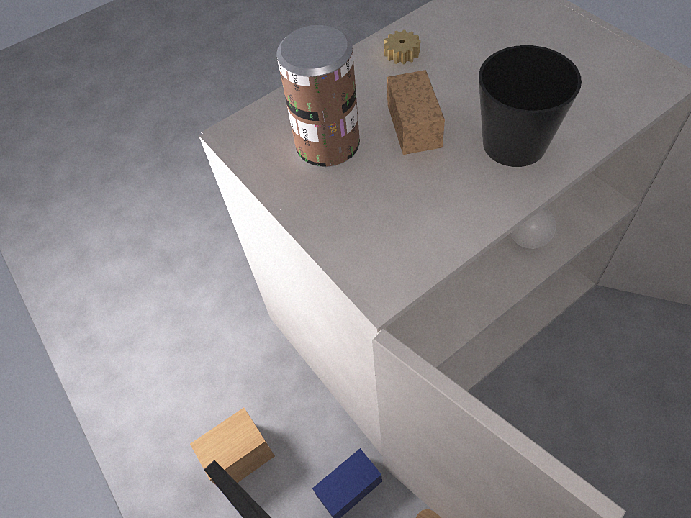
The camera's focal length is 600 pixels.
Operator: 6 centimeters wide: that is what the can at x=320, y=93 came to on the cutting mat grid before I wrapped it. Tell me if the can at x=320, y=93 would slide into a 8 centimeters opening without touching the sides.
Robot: Yes.
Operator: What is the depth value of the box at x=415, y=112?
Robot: 55 centimeters.
